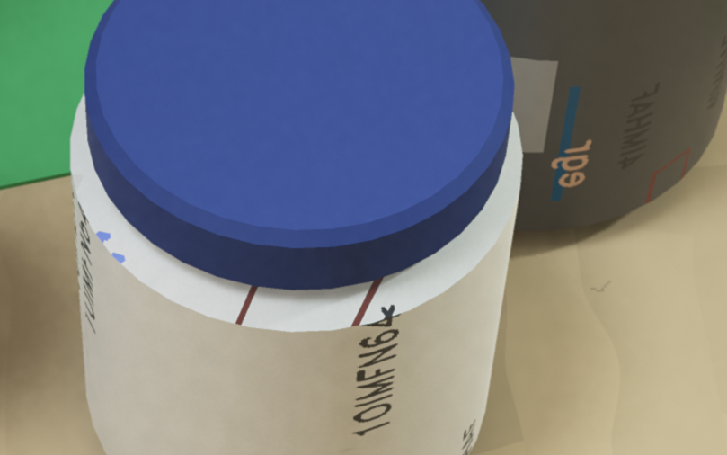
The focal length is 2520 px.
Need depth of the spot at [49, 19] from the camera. 539 mm
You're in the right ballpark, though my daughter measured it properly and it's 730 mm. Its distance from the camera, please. 730 mm
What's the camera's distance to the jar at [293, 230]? 528 mm
